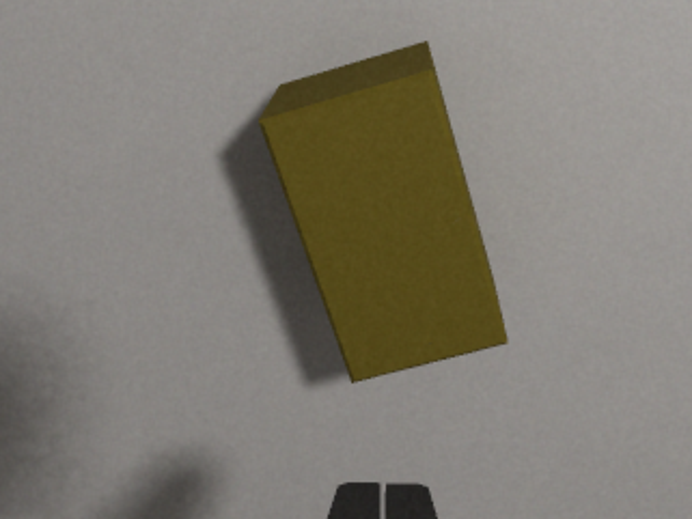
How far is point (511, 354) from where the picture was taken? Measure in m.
0.301 m
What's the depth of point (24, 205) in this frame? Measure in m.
0.291 m
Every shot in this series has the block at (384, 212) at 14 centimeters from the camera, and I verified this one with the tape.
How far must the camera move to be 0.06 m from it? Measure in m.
0.08 m
